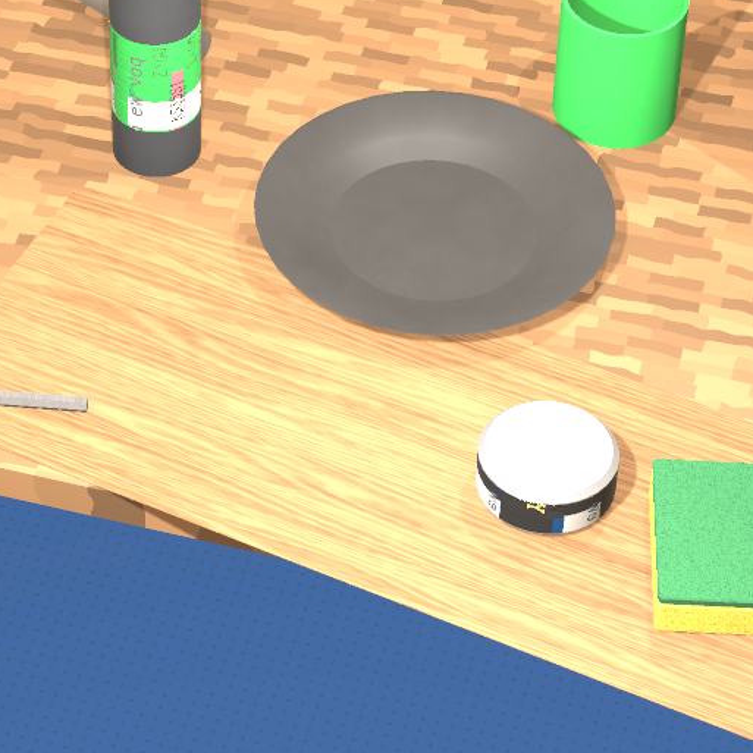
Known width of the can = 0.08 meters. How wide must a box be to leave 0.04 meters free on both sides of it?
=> That comes to 0.16 meters.
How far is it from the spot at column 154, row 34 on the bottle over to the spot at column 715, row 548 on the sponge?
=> 0.47 meters
